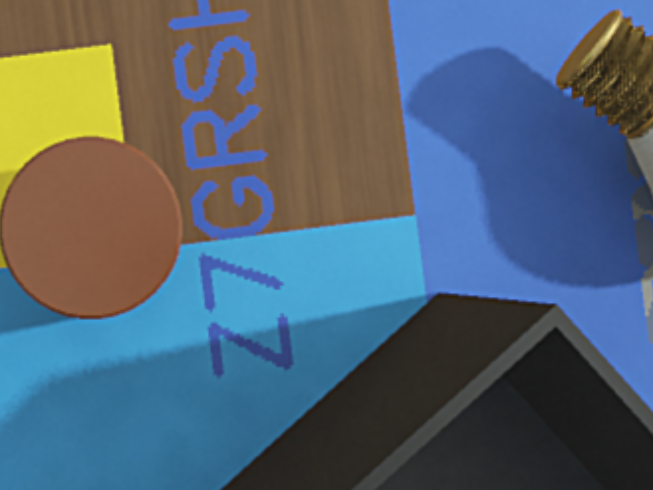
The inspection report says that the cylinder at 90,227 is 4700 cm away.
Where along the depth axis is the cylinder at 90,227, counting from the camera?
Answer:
About 17.4 cm, going by the photo. Is 4700 cm a typo?
